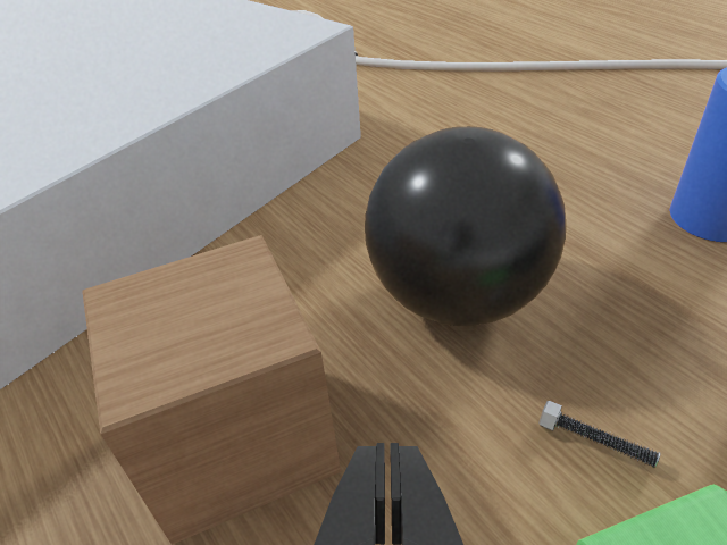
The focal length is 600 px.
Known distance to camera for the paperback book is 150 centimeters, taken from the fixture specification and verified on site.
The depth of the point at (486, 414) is 19 centimeters.
